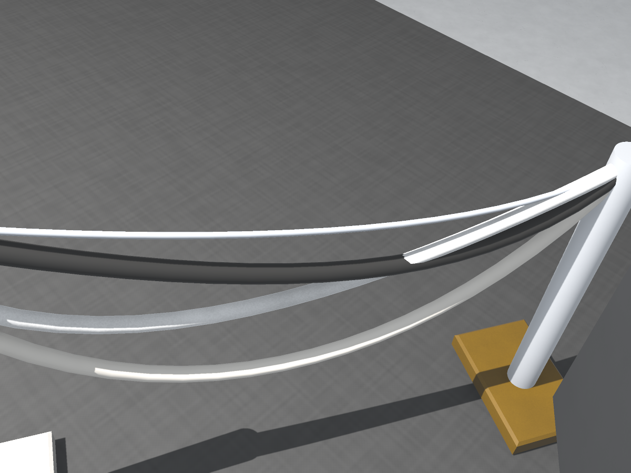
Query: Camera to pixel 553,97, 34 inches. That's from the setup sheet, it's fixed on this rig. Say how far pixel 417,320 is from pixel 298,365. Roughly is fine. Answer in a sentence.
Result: It comes to 3 inches.
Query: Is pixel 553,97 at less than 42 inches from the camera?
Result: yes
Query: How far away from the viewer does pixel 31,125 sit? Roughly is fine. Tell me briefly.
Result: 29 inches.
